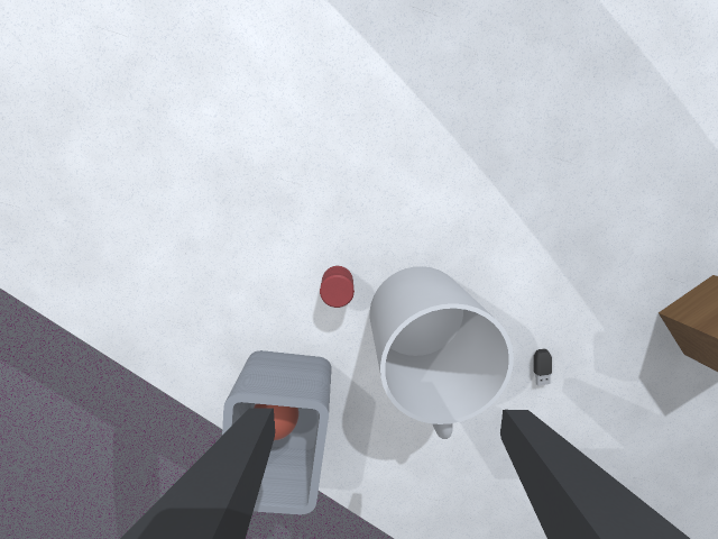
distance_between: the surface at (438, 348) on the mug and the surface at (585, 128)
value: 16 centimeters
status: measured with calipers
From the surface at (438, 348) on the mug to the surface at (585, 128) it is 16 centimeters.
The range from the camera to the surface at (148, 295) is 21.9 centimeters.
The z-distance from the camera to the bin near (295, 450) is 24.8 centimeters.
